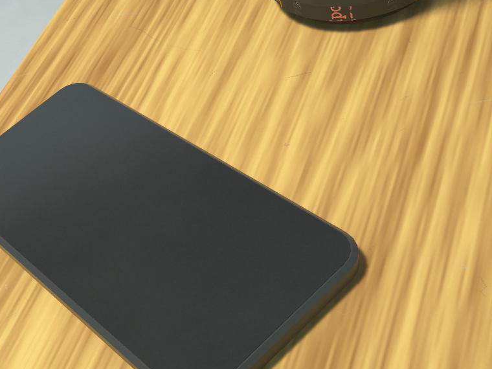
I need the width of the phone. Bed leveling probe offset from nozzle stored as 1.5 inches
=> 2.8 inches
